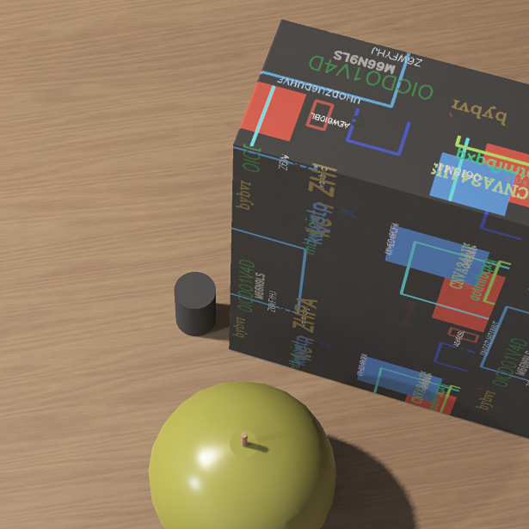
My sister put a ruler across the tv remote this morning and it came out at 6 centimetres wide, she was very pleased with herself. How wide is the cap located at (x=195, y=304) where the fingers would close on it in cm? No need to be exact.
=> about 2 centimetres
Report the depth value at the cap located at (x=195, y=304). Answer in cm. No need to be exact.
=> about 61 centimetres
